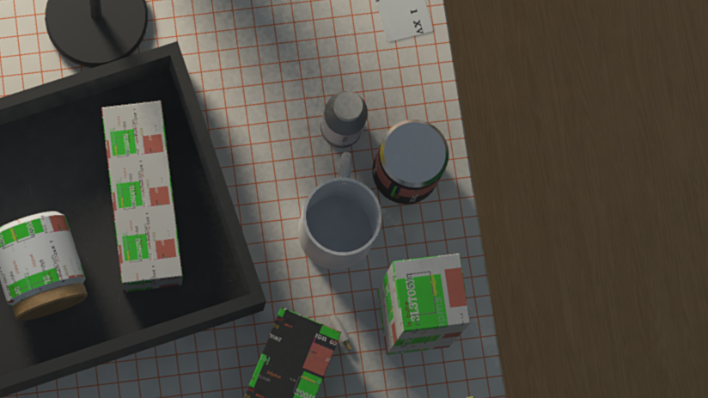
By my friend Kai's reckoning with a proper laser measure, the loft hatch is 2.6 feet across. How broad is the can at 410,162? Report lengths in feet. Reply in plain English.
Looks like 0.2 feet.
